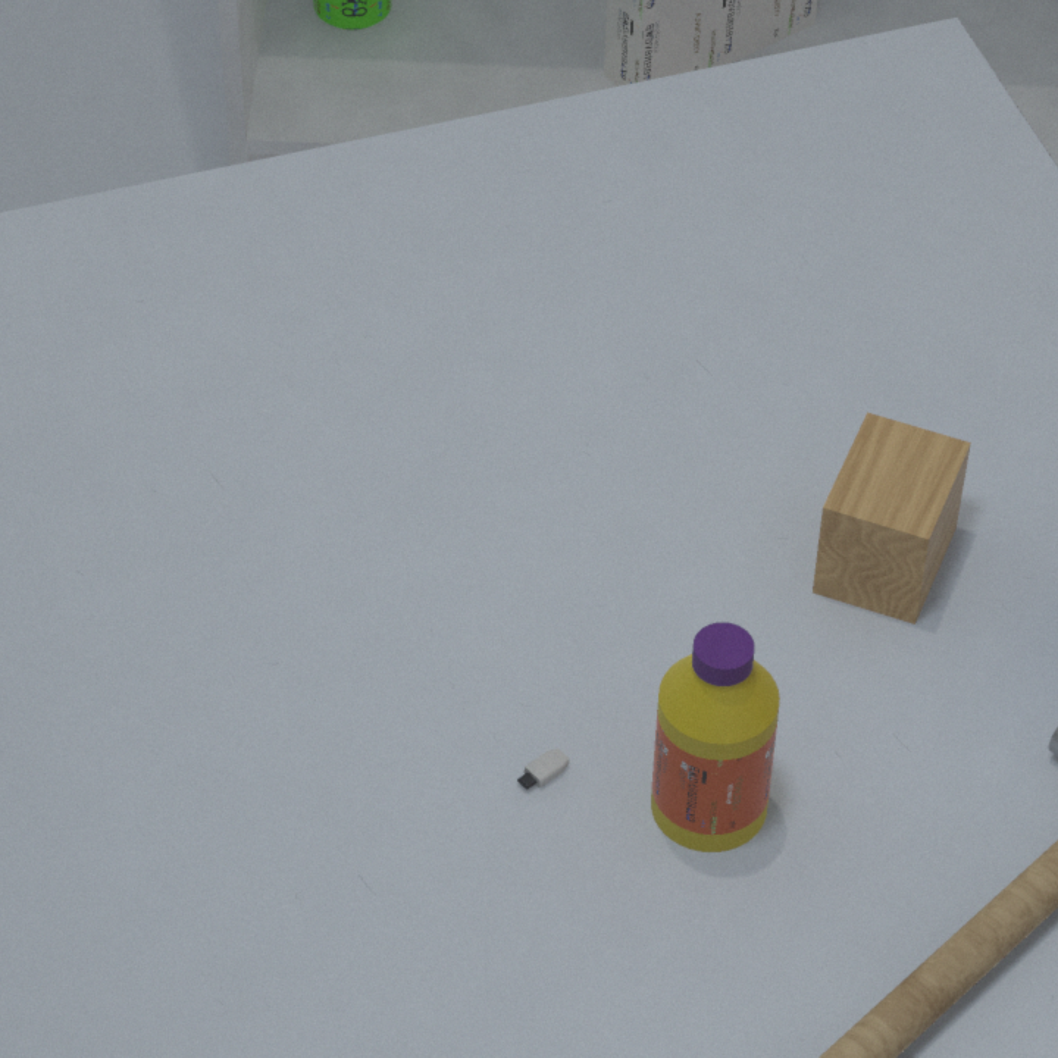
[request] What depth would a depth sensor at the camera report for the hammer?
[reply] ~1.57 m
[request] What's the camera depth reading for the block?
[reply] ~1.67 m
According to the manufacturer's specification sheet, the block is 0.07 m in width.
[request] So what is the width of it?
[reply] 0.07 m
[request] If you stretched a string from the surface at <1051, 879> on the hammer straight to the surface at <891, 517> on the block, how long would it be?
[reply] ~0.21 m
